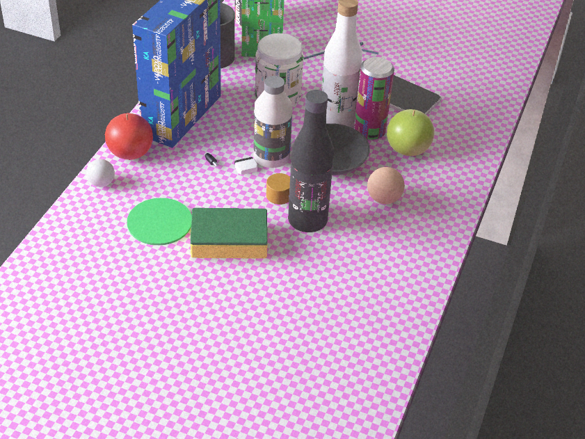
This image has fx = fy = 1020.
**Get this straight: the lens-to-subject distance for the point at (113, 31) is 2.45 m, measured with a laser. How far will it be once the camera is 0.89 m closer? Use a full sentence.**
That would be 1.56 m.

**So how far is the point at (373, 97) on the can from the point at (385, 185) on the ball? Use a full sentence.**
Between the point at (373, 97) on the can and the point at (385, 185) on the ball, the distance is 0.12 m.

